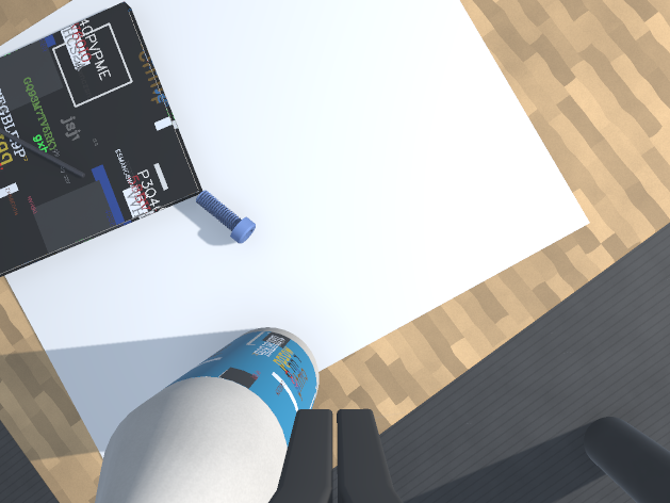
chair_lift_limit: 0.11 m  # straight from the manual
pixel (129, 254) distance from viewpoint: 0.314 m.
